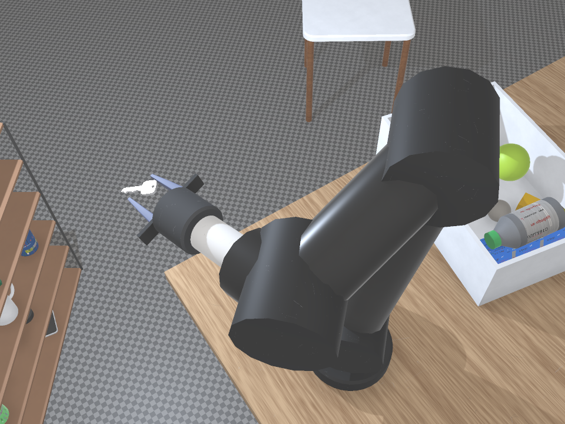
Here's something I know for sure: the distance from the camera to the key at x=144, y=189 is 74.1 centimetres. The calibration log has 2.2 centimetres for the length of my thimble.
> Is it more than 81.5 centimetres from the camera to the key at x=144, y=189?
no
